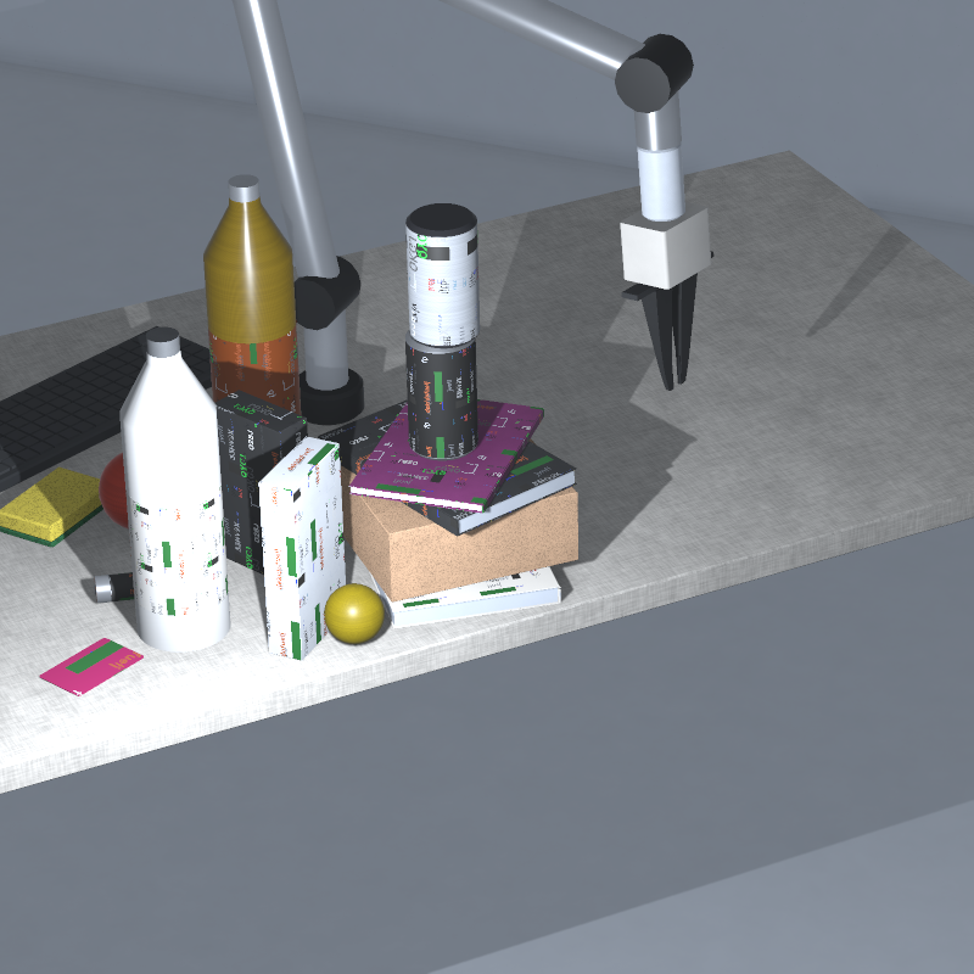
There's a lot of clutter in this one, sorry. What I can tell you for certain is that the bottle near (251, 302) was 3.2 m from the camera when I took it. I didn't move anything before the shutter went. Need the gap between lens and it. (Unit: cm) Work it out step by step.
Distance from the camera = 320.0 cm (as stated)
Answer: 320.0 cm
